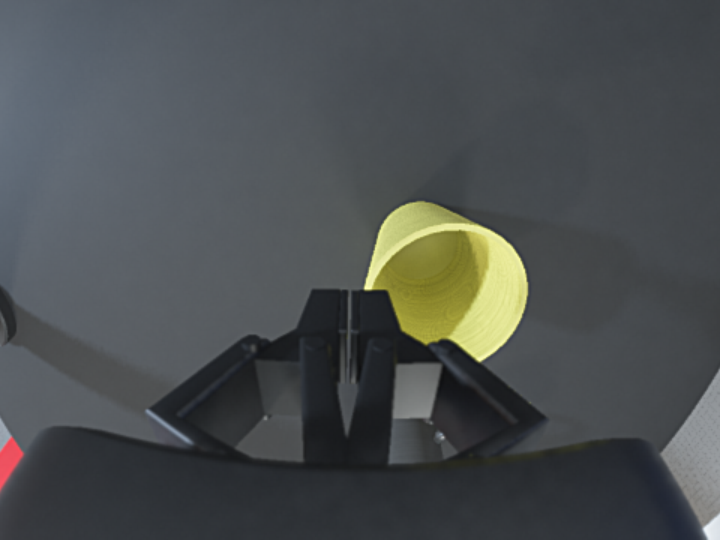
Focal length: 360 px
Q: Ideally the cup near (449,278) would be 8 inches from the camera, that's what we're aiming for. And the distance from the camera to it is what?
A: 10 inches
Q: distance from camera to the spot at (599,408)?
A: 13 inches
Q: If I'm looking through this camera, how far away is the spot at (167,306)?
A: 11 inches
